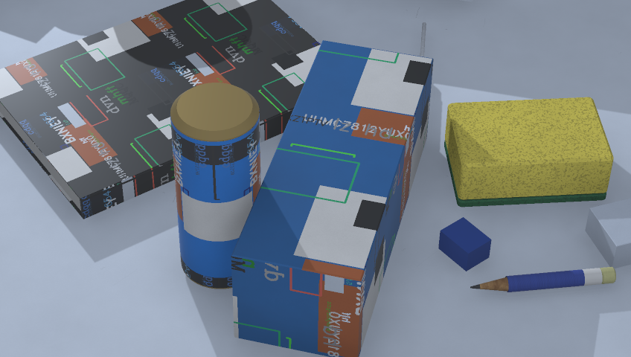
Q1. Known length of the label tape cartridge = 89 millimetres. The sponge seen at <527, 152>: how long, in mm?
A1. 112

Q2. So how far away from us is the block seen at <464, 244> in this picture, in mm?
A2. 940

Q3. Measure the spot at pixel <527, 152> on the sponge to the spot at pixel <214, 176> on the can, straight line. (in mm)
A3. 233

